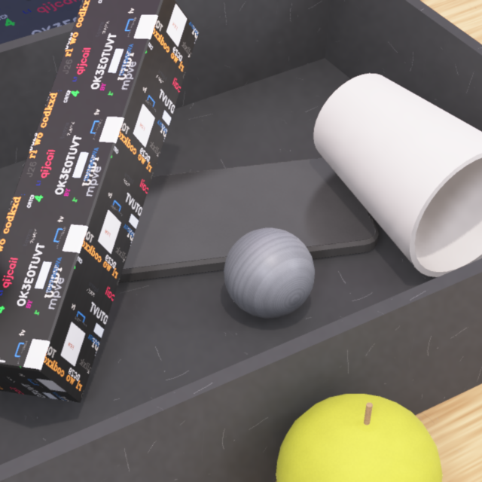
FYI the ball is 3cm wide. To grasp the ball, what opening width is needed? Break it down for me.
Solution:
Actual size = 3.0 cm (from the question)
Answer: 3.0 cm
